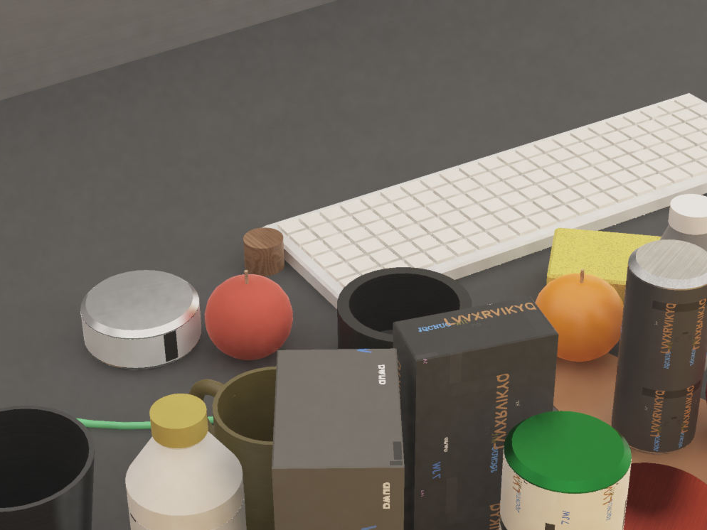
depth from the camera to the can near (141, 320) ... 108 centimetres
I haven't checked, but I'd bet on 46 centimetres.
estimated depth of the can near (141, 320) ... 108 centimetres
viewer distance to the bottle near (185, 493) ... 80 centimetres
